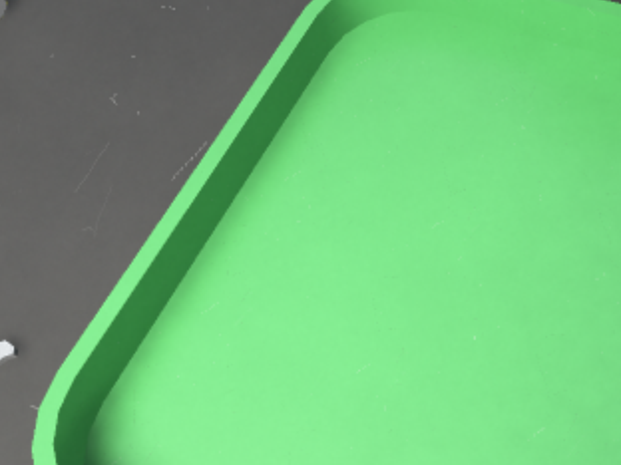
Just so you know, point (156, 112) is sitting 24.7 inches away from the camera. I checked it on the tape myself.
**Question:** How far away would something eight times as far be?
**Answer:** 197.6 inches.

